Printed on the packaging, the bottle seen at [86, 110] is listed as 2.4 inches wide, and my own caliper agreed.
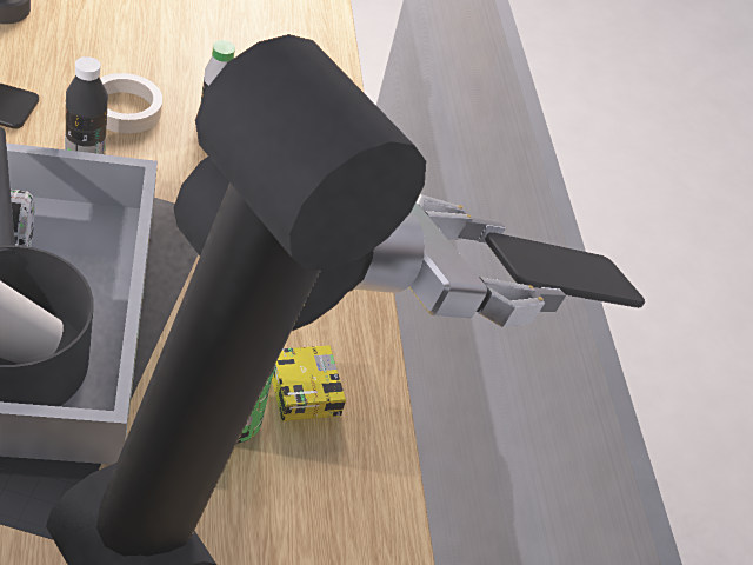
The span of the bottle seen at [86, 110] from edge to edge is 2.4 inches.
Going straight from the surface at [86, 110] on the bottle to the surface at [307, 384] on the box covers 21.8 inches.
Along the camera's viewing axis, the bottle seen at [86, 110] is 69.4 inches out.
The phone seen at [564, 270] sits 50.9 inches from the camera.
